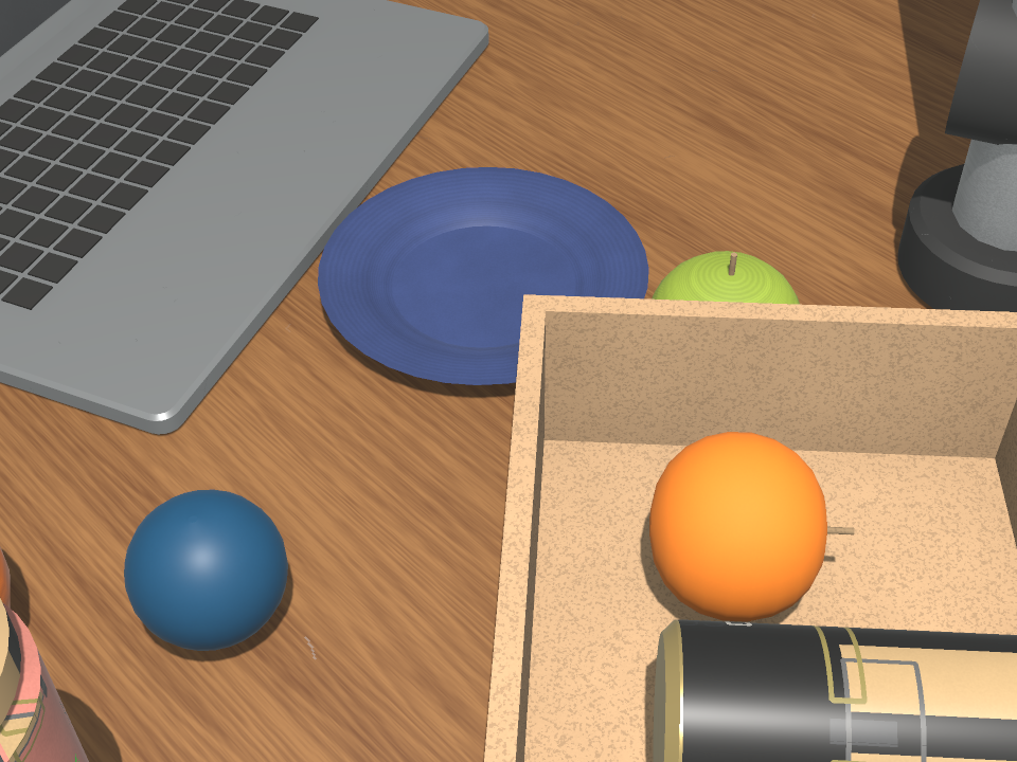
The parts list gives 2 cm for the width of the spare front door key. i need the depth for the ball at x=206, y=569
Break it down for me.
Actual span ≈ 5.5 cm
Edges: (124, 570), (287, 570)
Apparent span = 287 - 124 = 163 px
Focal length ≈ 1380 px
Distance = focal length * actual span / apparent span = 1380 * 5.5 / 163 = 46.6 cm
